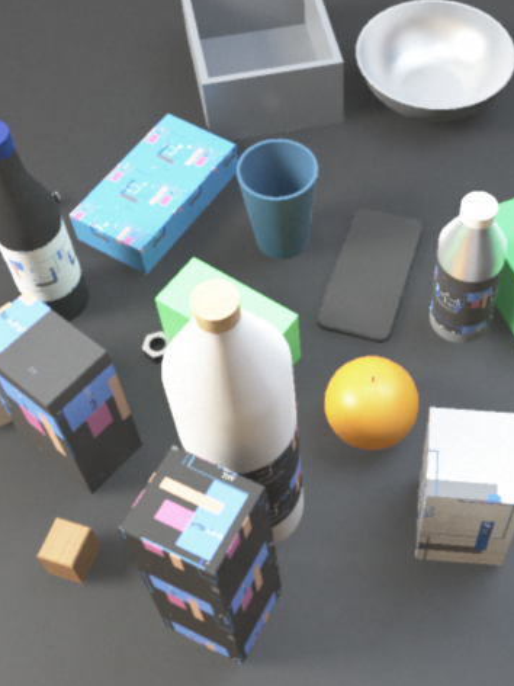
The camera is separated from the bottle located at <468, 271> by 85.5 cm.
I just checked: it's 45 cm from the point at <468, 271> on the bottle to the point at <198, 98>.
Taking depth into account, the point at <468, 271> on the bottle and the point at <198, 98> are 45 cm apart.
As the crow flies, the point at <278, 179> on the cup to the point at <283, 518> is 35.9 cm.
